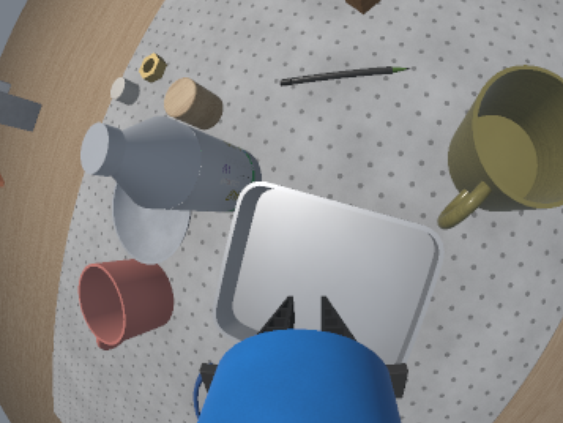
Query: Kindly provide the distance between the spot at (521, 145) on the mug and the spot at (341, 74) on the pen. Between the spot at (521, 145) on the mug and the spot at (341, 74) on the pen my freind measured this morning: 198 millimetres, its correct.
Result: 198 millimetres
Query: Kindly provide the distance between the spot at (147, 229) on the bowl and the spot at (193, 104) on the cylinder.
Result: around 179 millimetres
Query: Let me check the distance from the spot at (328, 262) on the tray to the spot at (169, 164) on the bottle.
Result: around 177 millimetres
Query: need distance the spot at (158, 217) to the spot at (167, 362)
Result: around 201 millimetres
